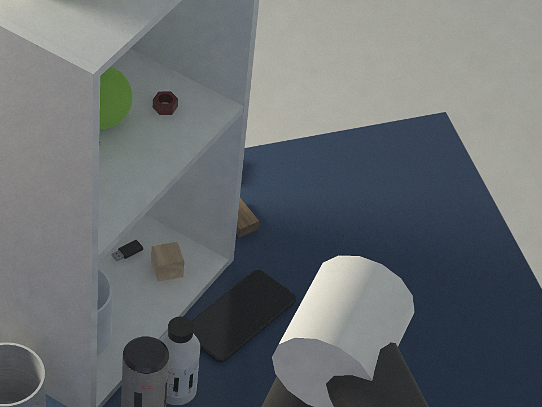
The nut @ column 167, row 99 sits 2.07 m from the camera.
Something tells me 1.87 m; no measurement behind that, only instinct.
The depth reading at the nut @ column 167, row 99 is 2.07 m.
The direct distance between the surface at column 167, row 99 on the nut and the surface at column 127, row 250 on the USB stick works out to 0.28 m.
